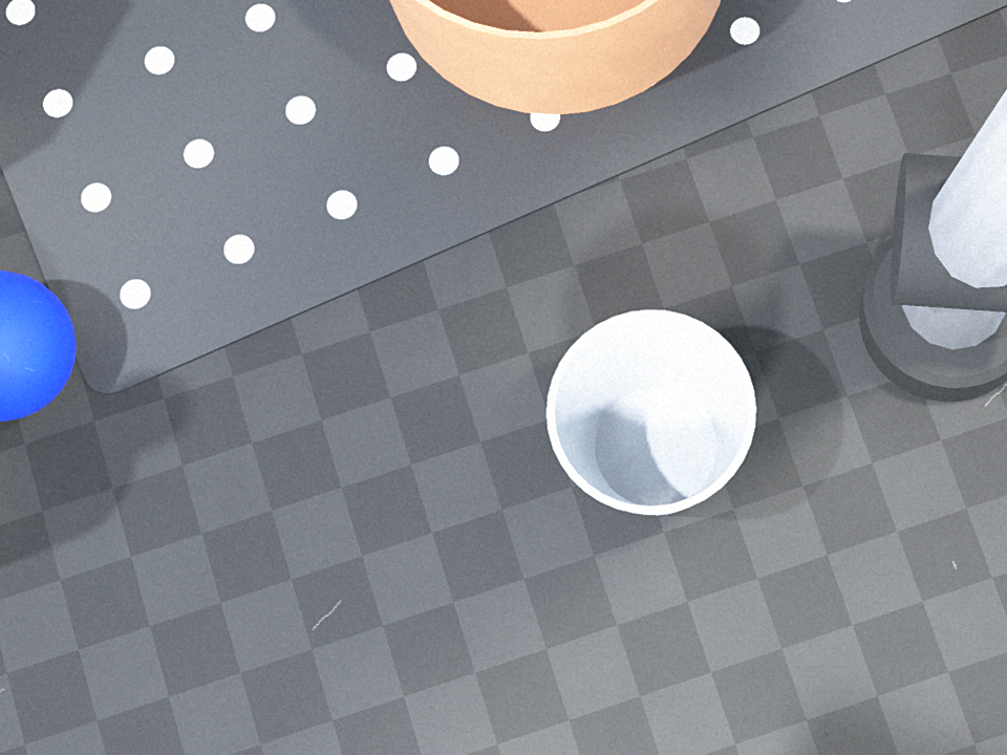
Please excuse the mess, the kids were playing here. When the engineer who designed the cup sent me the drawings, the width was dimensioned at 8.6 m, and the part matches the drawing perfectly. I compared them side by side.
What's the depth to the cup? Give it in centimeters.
Approximately 92.7 cm
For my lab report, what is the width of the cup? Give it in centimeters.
Roughly 8.6 cm. The 8.6 m figure must have the wrong number or unit.
